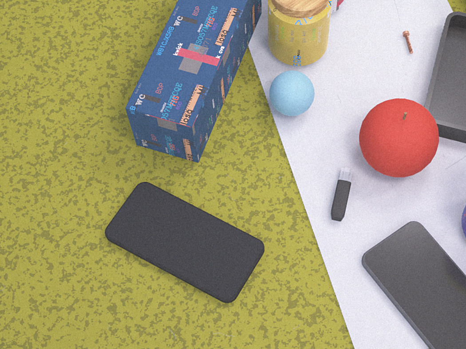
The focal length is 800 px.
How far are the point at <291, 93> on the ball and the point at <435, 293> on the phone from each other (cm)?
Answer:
Roughly 23.8 centimetres
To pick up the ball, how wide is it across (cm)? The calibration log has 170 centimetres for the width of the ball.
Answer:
That 170 centimetres doesn't fit this picture. I'd estimate 4.5 centimetres.
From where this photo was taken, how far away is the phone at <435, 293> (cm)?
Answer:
Roughly 73.7 centimetres
